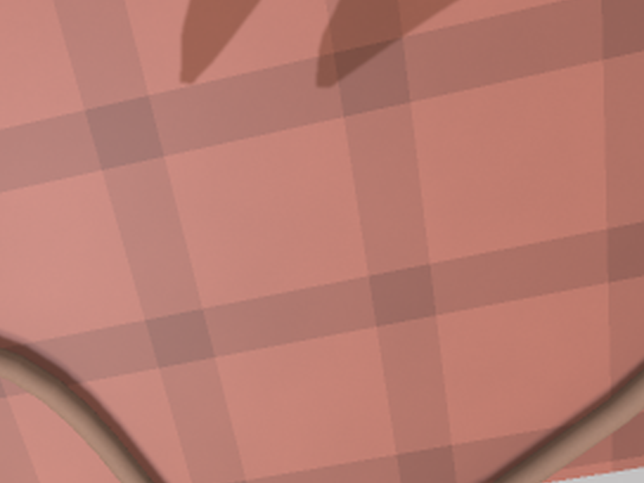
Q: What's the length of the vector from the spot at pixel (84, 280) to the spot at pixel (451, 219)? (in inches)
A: 3.2
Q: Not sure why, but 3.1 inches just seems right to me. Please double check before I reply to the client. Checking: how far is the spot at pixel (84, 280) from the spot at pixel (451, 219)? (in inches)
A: 3.2
